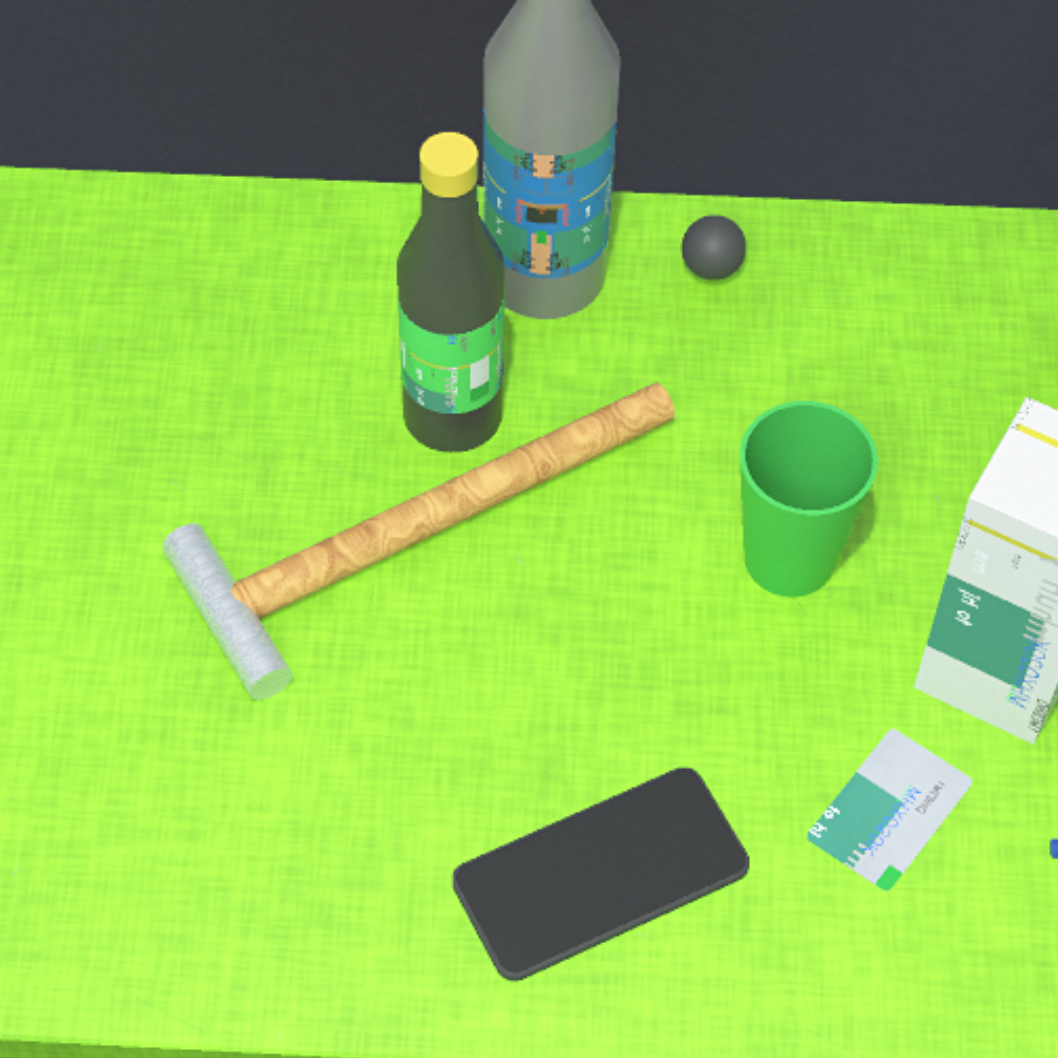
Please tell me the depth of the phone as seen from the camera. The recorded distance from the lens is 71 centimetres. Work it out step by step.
Depth = 71.0 cm (from the question)
So the depth is 71.0 cm.
